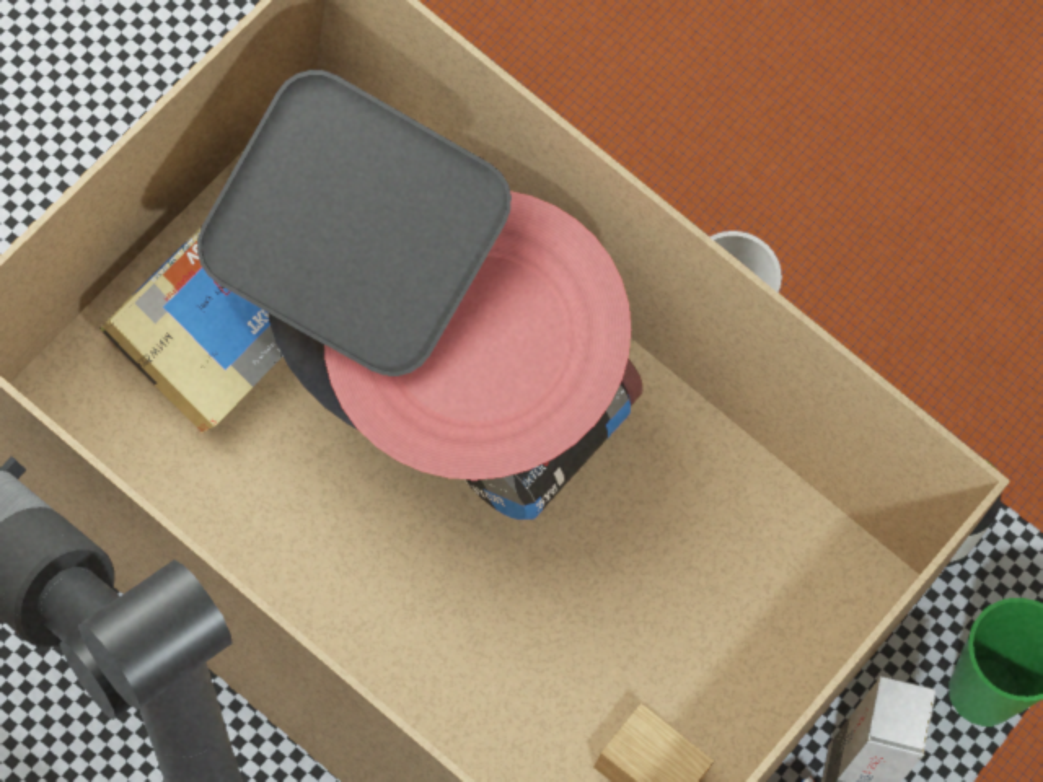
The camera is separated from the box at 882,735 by 2.2 metres.
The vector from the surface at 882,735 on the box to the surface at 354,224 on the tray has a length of 0.5 metres.
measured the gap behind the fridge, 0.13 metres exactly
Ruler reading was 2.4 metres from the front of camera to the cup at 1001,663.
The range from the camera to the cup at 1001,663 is 2.4 metres.
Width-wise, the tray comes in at 0.2 metres.
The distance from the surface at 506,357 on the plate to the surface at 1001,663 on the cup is 0.4 metres.
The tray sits 2.3 metres from the camera.
